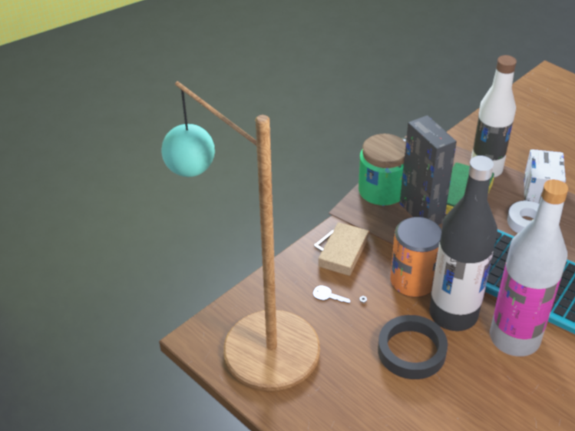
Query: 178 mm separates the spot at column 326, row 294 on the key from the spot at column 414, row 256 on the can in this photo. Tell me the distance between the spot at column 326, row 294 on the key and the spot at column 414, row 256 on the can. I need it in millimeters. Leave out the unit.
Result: 178
